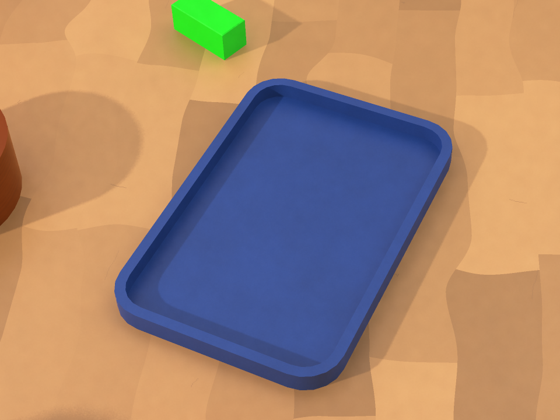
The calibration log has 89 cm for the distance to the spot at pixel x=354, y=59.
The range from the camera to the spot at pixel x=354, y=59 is 89 cm.
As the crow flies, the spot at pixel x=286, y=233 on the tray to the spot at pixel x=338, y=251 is 4 cm.
